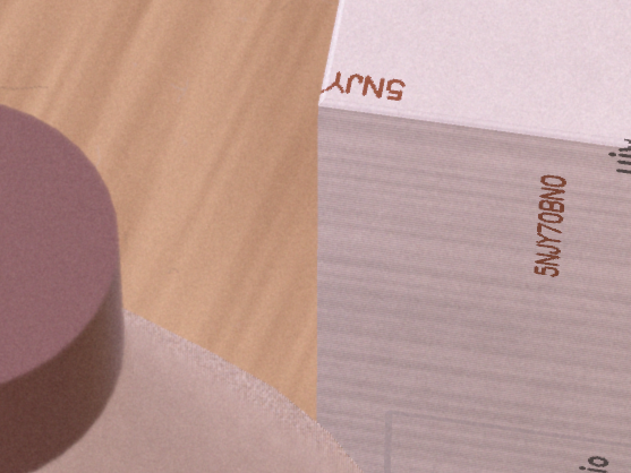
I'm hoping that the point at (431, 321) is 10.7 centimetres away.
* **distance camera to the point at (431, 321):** 62.1 centimetres.
